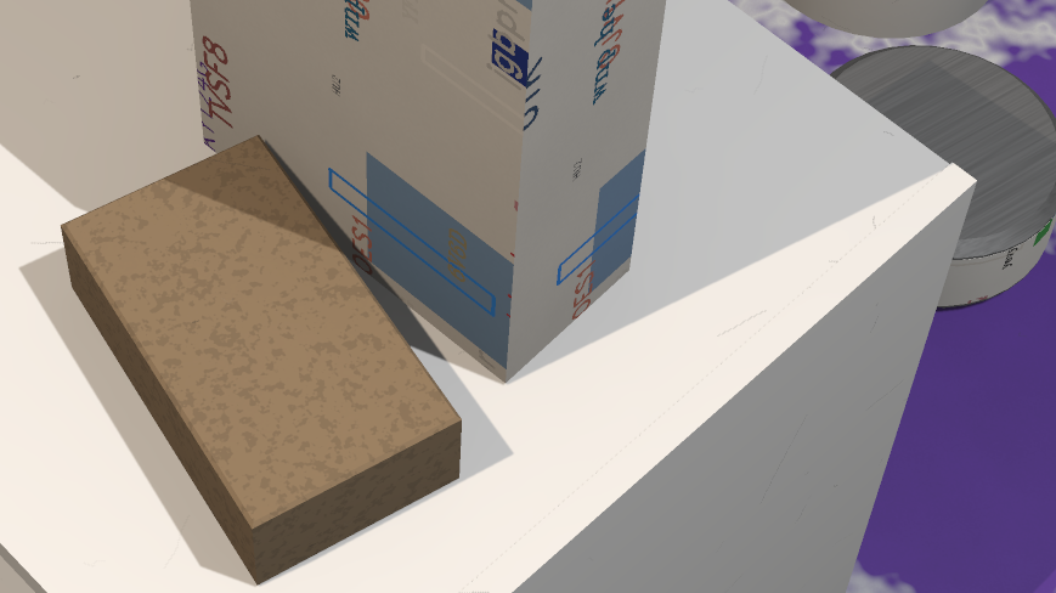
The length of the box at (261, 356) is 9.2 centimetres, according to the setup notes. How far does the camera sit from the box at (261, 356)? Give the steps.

Actual size ≈ 9.2 cm (given)
Opposite edges: (158, 180), (372, 523)
Size in the image = √((372 - 158)² + (523 - 180)²) = 404 px
Focal length ≈ 2390 px
Distance from the camera = focal length · actual size / size in the image = 2390 · 9.2 / 404 = 54.4 cm
